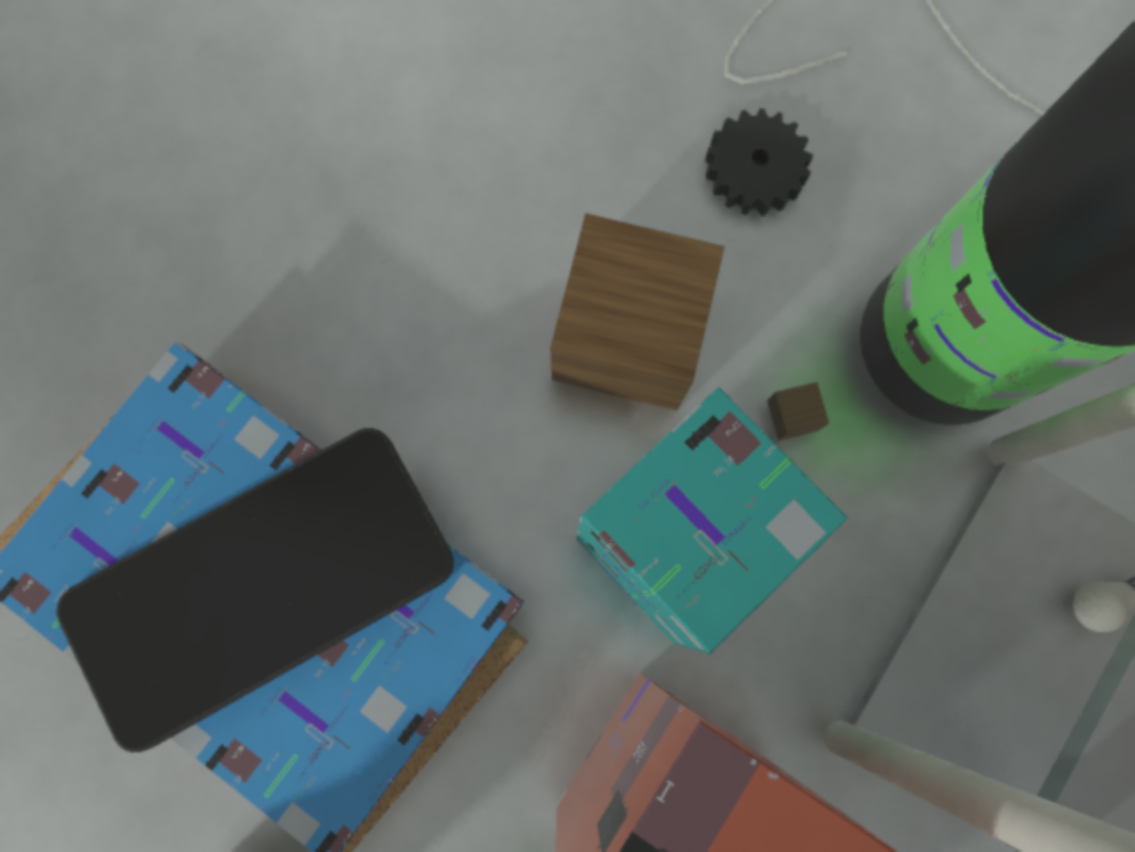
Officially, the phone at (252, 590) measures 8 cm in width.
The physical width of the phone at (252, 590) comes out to 8 cm.
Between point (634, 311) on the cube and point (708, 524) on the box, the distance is 13 cm.
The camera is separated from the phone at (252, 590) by 47 cm.
